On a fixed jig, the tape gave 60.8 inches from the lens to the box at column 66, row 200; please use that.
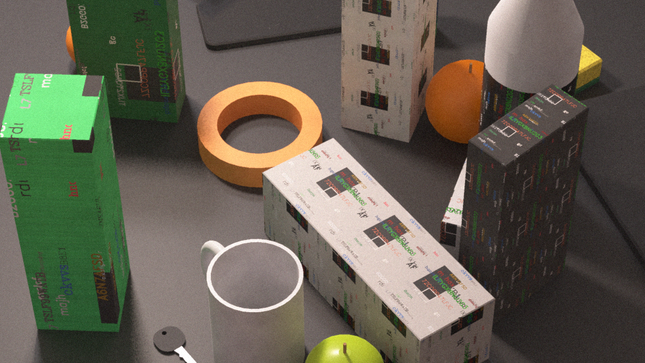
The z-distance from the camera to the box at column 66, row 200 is 60.8 inches.
